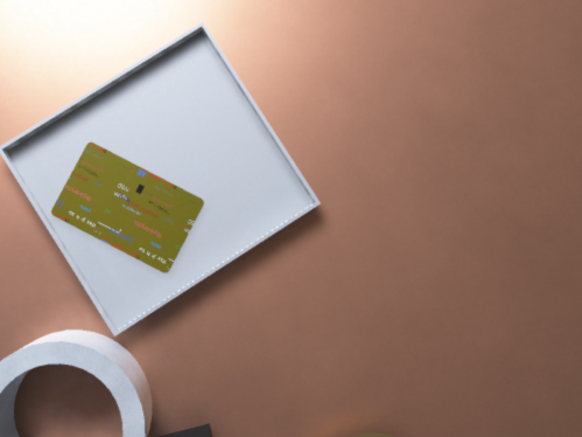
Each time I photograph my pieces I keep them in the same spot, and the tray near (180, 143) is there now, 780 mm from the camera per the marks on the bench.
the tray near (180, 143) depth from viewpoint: 780 mm
